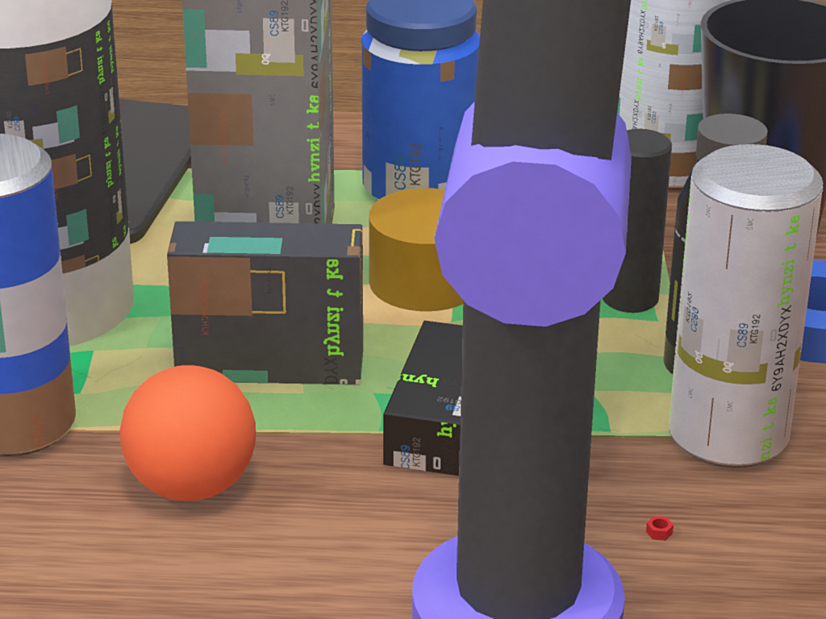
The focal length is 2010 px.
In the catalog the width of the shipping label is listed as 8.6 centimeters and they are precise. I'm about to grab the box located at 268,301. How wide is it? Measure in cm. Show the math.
Depth ≈ 89.9 cm
Opposite edges: (170, 301), (362, 304)
Apparent size = sqrt((362 - 170)^2 + (304 - 301)^2) = 192 px
True size = depth * apparent size / focal length = 89.9 * 192 / 2010 = 8.6 cm
